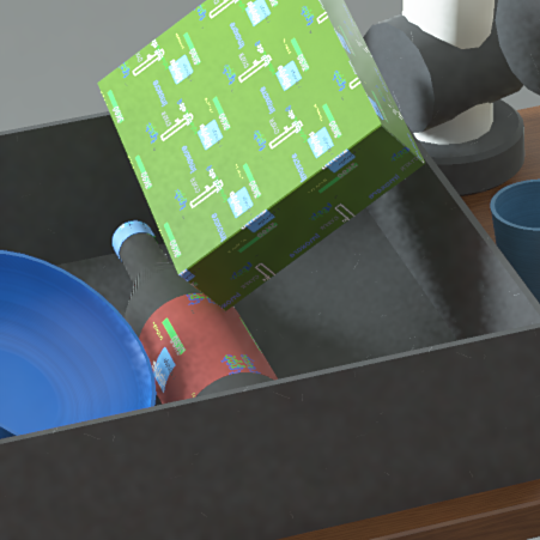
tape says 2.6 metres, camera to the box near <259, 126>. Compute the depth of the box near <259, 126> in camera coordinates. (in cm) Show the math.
Distance from the camera ≈ 260.0 cm, as given
Answer: 260.0 cm
